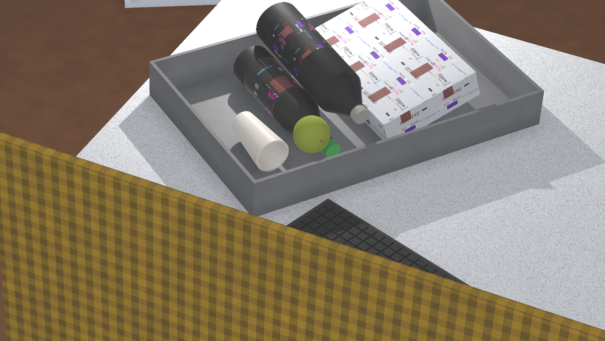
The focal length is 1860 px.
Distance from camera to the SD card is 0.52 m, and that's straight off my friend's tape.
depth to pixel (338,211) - 3.18 m
